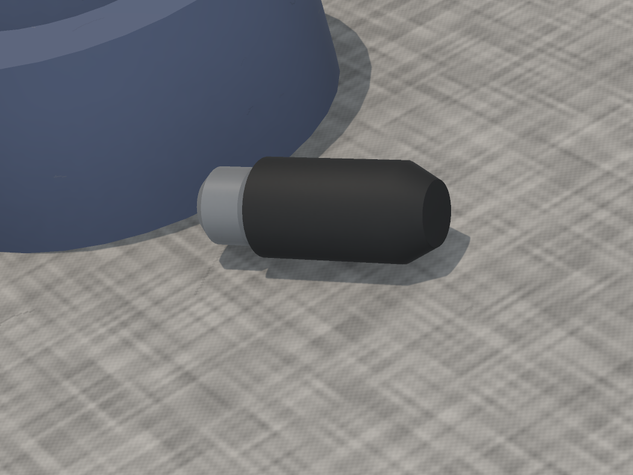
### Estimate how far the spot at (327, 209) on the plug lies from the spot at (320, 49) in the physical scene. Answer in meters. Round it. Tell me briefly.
Just about 0.08 m.

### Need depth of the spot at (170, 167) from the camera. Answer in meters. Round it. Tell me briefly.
Somewhere near 0.51 m.

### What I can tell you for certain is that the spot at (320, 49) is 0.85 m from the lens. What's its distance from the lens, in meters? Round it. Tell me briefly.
0.85 m.

